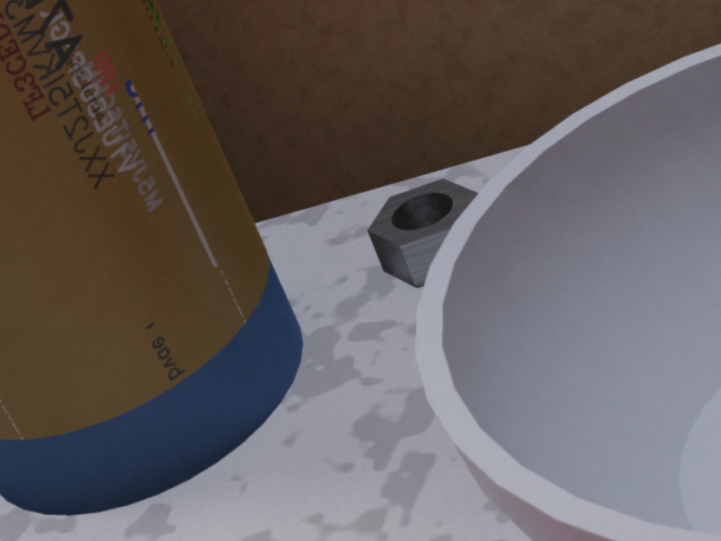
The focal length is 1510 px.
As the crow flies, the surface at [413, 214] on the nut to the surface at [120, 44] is 7 centimetres.
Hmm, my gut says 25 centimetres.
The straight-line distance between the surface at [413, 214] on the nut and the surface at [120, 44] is 7 centimetres.
